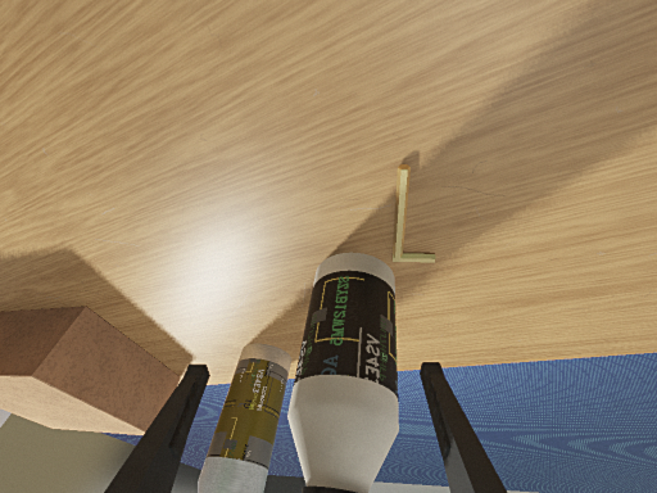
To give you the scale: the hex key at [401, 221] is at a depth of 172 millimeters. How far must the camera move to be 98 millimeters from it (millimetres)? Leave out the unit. 74
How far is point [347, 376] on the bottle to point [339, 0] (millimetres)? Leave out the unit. 150
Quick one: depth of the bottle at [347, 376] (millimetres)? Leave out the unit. 146
